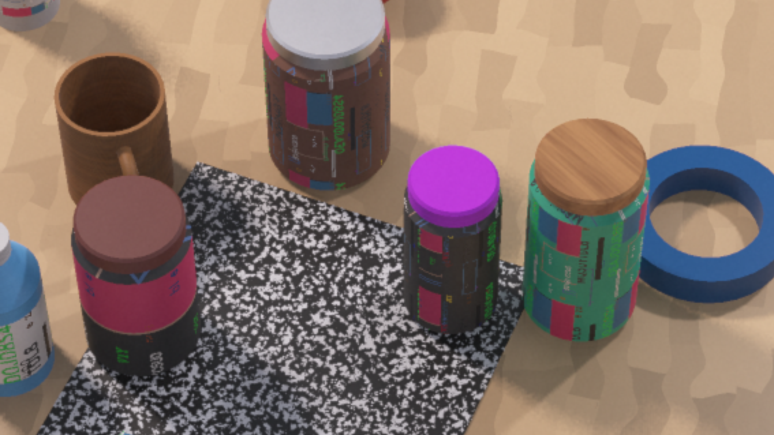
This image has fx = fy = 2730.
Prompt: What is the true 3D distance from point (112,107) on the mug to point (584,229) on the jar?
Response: About 0.36 m.

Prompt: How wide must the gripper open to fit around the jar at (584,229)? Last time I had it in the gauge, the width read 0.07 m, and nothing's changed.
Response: 0.07 m.

